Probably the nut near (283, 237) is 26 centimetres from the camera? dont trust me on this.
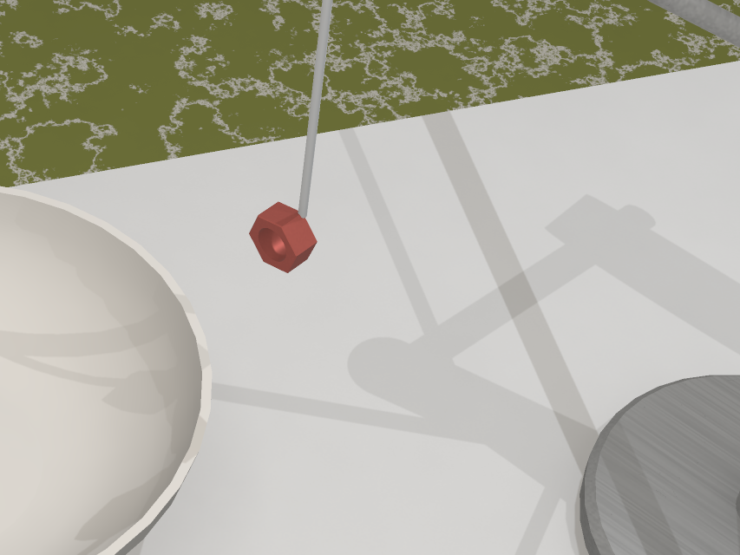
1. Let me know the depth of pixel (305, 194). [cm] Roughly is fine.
~46 centimetres
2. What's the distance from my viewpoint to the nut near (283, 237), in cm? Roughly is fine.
~46 centimetres
